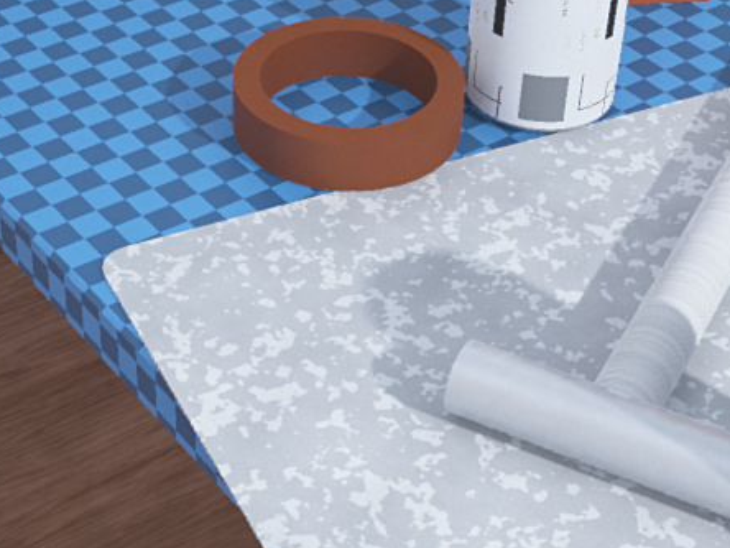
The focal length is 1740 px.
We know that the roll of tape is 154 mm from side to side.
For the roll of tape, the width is 154 mm.
